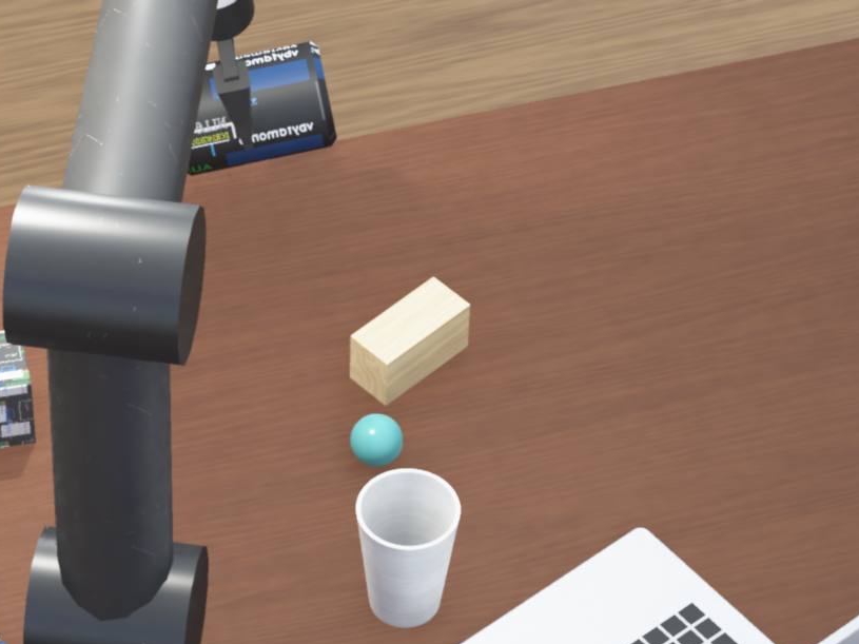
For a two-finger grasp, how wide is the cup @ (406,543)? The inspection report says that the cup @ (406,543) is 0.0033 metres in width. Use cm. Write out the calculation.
0.0033 metres can't be right, so I'll go by the picture.
Depth: about 297.7 cm
Endpoints: (363, 554), (453, 541)
Span in the image = sqrt((453 - 363)^2 + (554 - 541)^2) = 91 px
Focal length: about 3860 px
Real span = depth * span in the image / focal length = 297.7 * 91 / 3860 = 7.0 cm
